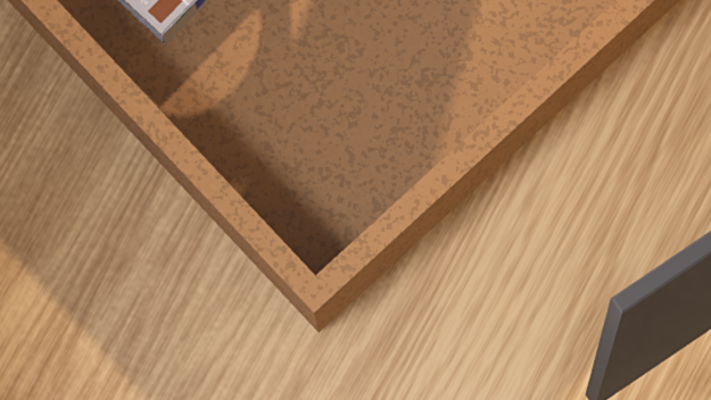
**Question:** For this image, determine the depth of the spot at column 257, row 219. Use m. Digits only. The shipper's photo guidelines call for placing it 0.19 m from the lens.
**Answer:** 2.09

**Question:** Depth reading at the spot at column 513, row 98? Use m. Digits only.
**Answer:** 2.09

